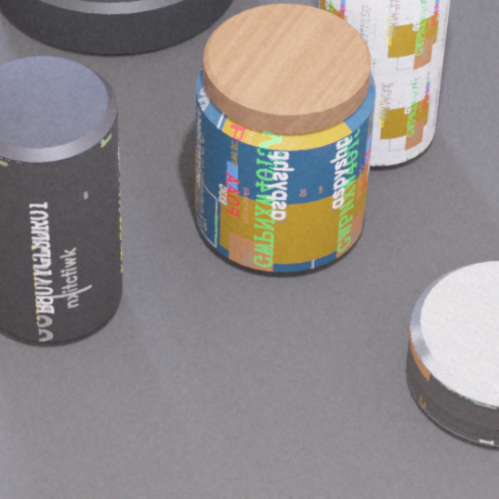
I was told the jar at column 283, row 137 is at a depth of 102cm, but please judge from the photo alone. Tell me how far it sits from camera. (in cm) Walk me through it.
Physical span ≈ 12.4 cm
Edge pixels: (283, 271), (287, 4)
Span in pixels = sqrt((287 - 283)^2 + (271 - 4)^2) = 267 px
Focal length ≈ 2130 px
Depth = focal length * physical span / span in pixels = 2130 * 12.4 / 267 = 98.9 cm
